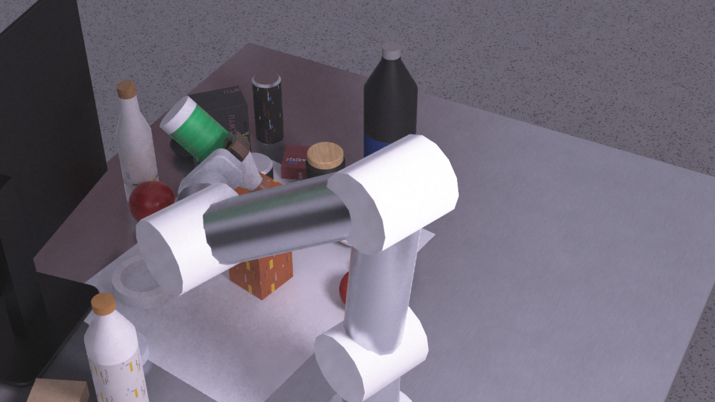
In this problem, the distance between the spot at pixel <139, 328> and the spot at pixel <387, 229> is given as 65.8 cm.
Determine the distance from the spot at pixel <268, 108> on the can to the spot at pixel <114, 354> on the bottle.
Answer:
68.4 cm
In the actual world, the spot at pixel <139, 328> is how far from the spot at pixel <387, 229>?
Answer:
65.8 cm
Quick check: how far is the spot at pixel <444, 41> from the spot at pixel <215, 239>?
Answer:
268.5 cm
